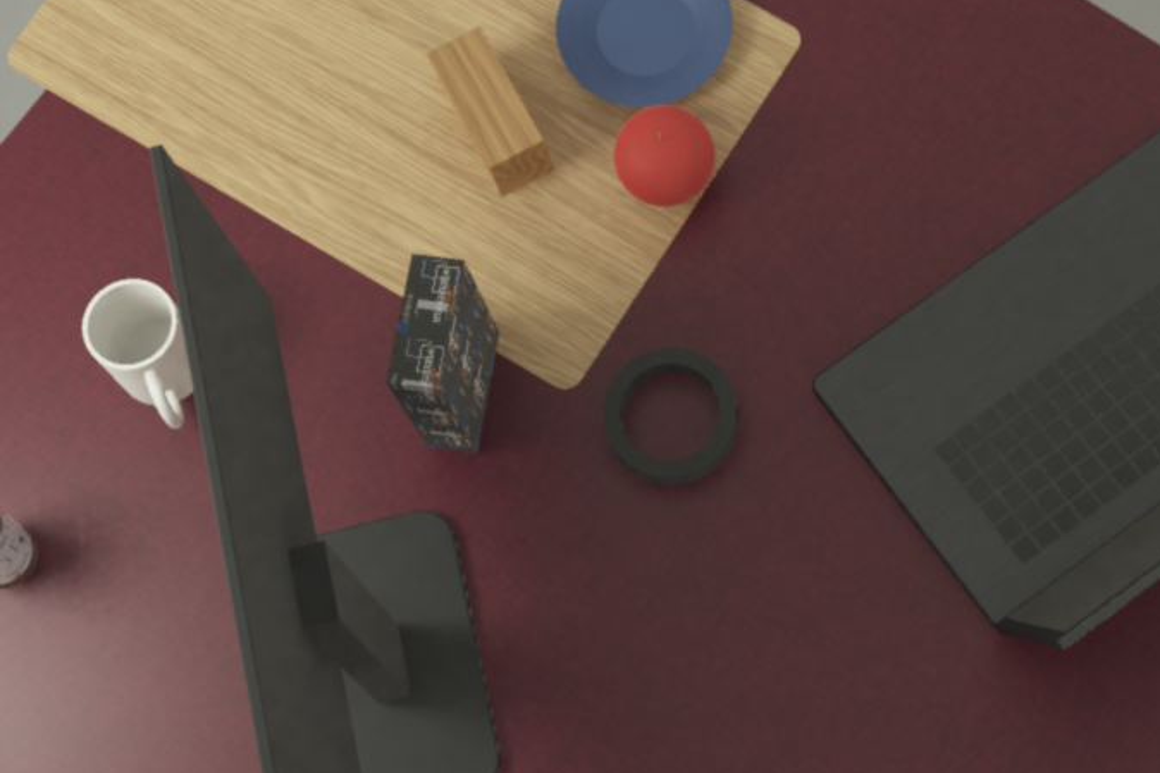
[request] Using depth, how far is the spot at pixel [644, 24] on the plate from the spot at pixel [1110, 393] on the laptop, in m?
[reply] Looks like 0.48 metres.
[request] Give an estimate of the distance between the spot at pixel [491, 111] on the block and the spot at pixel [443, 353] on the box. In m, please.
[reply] About 0.25 metres apart.
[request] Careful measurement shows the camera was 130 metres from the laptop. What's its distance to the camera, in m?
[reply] 130 metres can't be right. It looks like about 2.26 metres.
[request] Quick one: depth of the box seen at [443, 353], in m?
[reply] Around 2.12 metres.
